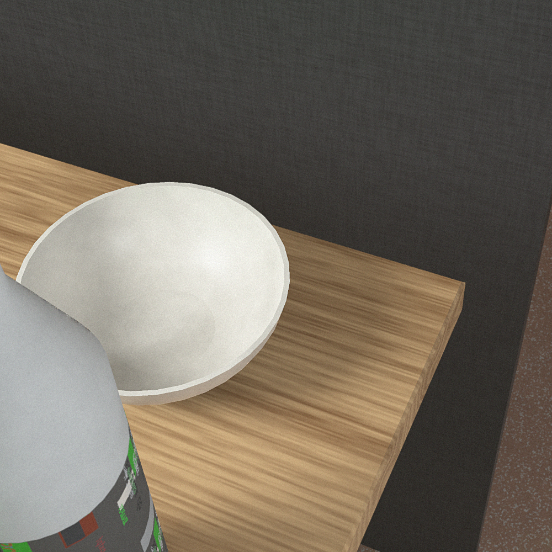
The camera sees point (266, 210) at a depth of 1028 millimetres.
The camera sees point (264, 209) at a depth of 1029 millimetres.
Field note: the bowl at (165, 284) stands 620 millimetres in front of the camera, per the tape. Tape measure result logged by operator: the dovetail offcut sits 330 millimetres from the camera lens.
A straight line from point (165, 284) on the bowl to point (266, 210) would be 422 millimetres long.
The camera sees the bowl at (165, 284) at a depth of 620 millimetres.
